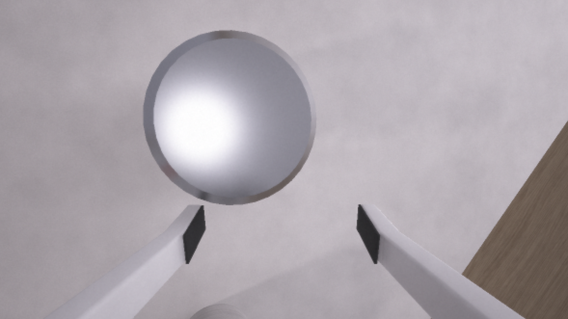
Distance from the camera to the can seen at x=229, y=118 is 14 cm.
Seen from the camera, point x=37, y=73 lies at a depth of 24.6 cm.
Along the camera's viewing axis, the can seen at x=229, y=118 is 14 cm out.
